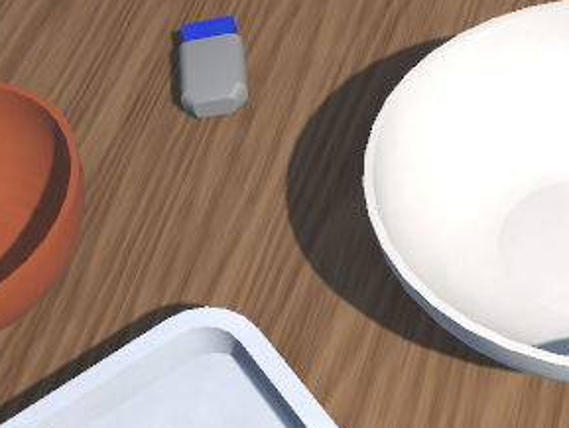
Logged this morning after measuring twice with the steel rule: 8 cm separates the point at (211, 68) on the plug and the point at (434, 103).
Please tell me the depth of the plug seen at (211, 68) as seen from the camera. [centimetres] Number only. 31.5
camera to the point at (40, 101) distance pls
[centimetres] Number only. 27.6
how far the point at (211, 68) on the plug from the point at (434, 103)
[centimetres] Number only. 8
